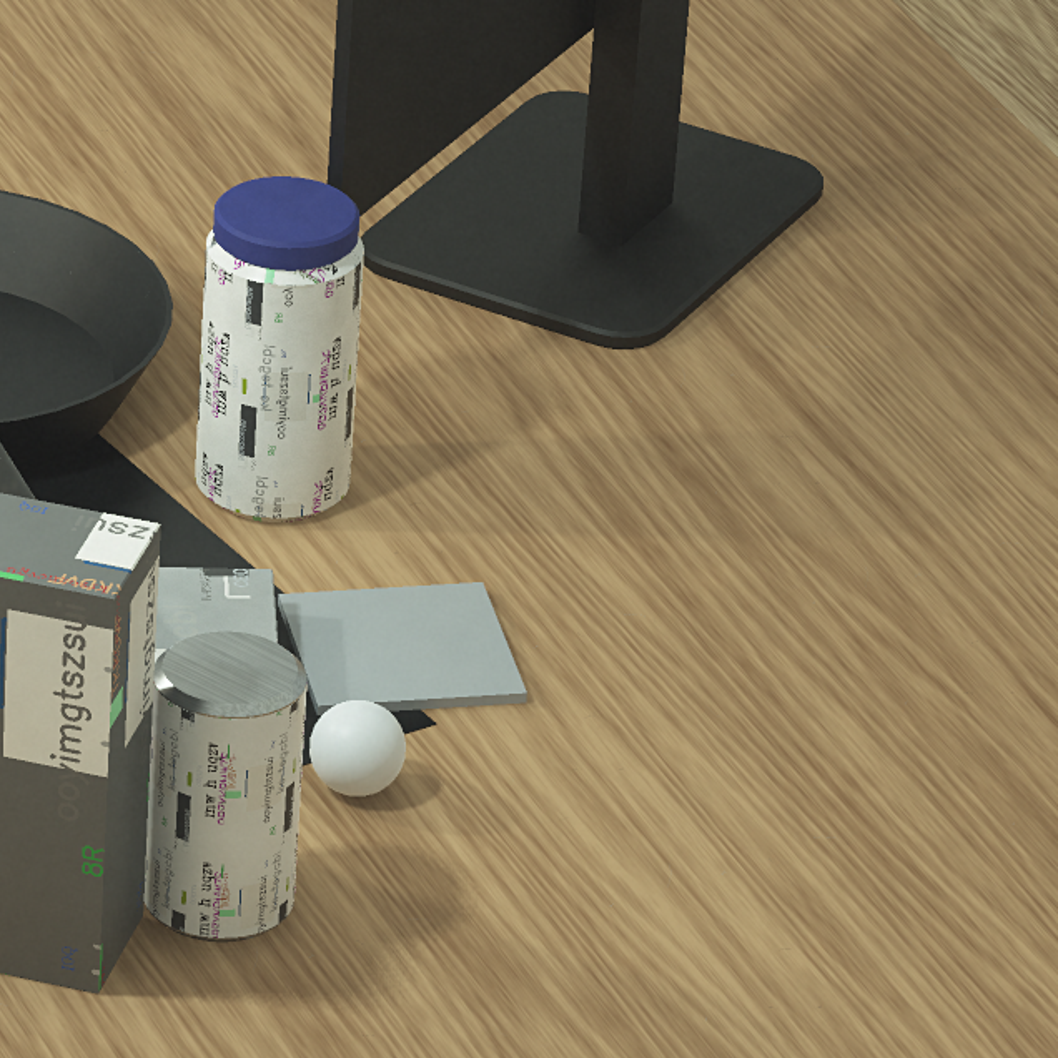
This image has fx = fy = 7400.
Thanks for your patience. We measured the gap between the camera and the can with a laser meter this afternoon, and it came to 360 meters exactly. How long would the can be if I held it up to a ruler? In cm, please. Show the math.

360 meters can't be right, so I'll go by the picture.
Distance ~ 318.0 cm
Edges: (218, 941), (232, 632)
Apparent span = sqrt((232 - 218)**2 + (941 - 632)**2) = 309 px
Real span = distance * apparent span / focal length = 318.0 * 309 / 7400 = 13.3 cm
